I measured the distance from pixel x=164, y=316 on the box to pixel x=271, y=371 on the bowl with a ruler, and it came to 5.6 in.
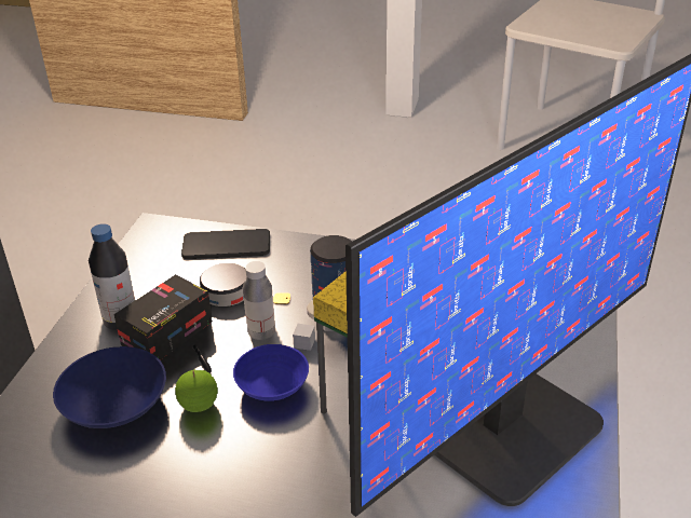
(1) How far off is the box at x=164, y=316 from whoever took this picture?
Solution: roughly 39.9 in
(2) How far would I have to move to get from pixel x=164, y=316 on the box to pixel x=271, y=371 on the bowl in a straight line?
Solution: 5.6 in
